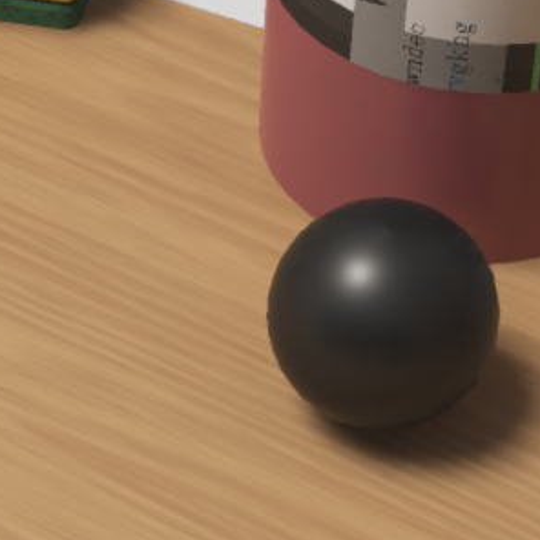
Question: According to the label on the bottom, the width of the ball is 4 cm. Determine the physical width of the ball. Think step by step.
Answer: Real size = 4.0 cm, as given
There's nothing to calculate: the width is 4.0 cm.
